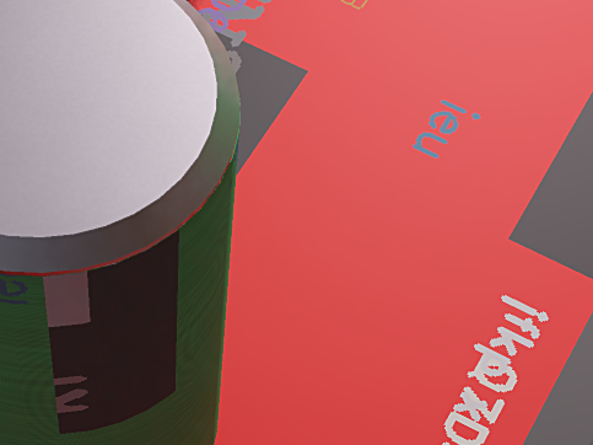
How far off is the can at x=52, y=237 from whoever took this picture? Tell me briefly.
The can at x=52, y=237 sits about 10.4 inches away.

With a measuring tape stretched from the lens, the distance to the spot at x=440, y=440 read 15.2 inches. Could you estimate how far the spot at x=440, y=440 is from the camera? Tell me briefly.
15.2 inches, going by the figure you gave.

